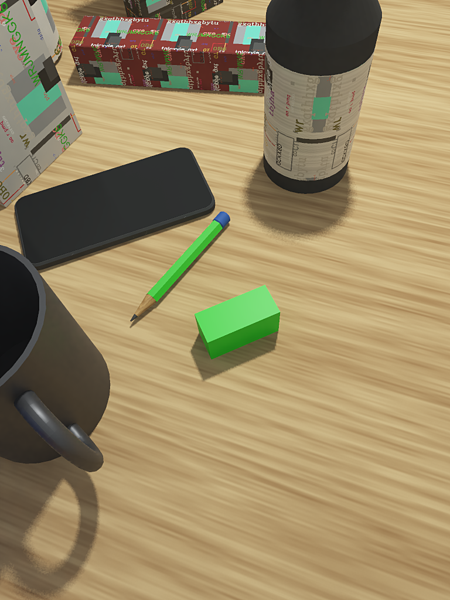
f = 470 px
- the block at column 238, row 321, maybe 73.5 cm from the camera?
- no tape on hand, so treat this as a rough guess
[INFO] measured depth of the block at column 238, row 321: 29.1 cm
